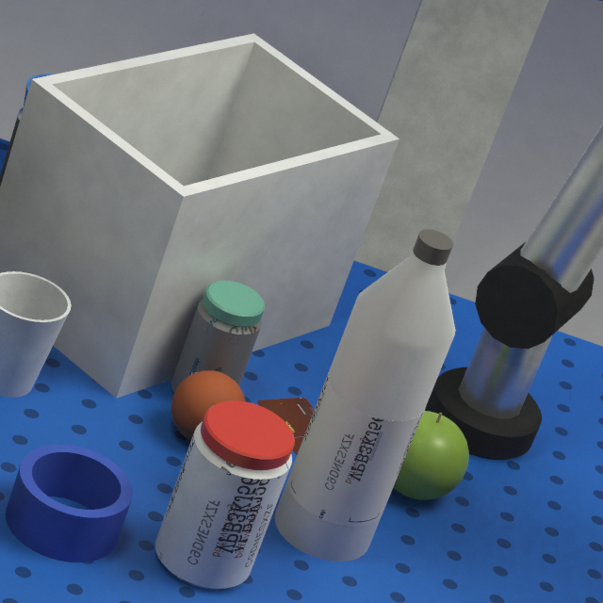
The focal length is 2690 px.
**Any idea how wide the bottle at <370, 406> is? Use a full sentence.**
The width of the bottle at <370, 406> is 0.09 meters.

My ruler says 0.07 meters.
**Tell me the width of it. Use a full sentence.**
The bottle at <370, 406> measures 0.07 meters across.

